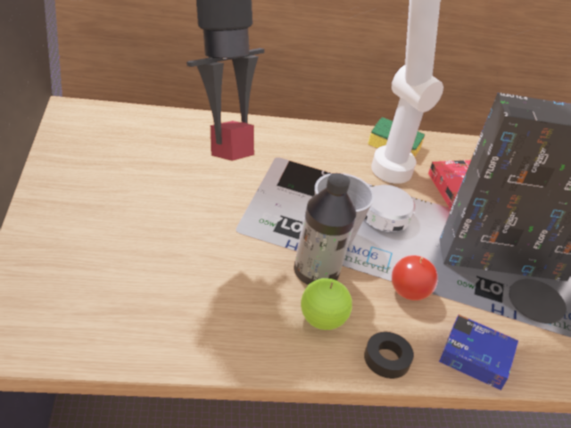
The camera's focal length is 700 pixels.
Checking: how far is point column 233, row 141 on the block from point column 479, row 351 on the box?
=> They're about 0.43 m apart.
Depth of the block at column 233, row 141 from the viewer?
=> Around 0.91 m.
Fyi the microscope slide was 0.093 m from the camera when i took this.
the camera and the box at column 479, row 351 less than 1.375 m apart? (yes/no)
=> yes
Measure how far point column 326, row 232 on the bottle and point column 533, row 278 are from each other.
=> Just about 0.374 m.
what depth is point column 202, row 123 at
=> That's 1.283 m.
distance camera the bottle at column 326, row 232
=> 0.942 m from the camera.
